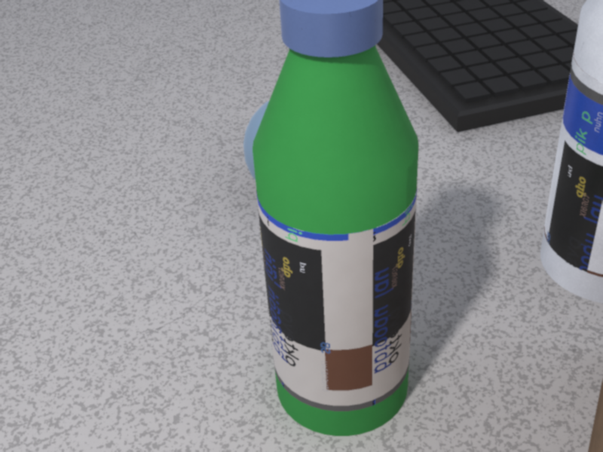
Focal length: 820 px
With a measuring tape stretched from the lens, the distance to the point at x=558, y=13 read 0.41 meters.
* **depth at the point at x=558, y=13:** 0.41 meters.
